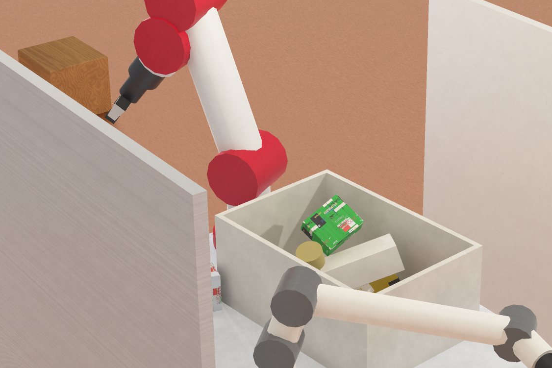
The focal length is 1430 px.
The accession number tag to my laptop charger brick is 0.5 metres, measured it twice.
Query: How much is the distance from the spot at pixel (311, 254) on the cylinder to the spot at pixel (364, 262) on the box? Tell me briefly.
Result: My estimate is 0.09 metres.
